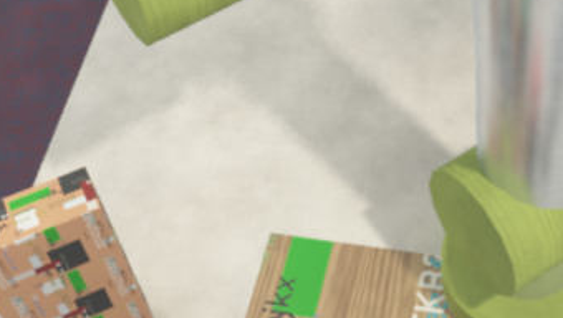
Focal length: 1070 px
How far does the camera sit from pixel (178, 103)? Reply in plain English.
That's 101cm.
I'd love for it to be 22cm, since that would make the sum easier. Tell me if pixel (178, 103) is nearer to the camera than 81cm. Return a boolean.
false
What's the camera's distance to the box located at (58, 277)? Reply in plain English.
Roughly 75cm from the viewpoint.
